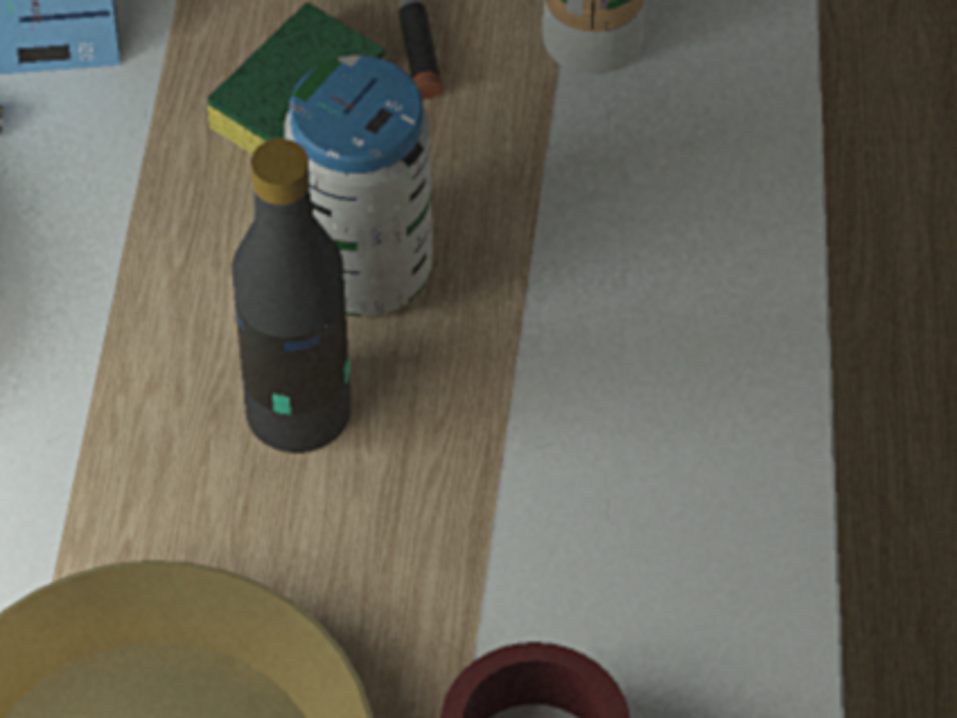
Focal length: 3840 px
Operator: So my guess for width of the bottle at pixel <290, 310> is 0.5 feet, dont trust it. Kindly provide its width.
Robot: ~0.2 feet
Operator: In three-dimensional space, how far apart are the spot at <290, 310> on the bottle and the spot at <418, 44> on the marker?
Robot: ~1 foot
